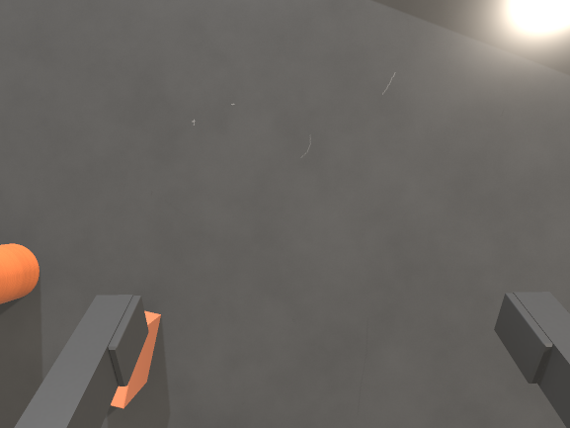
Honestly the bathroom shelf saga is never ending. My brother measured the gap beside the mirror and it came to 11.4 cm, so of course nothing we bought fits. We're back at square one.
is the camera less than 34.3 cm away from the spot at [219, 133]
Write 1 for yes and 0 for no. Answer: 1
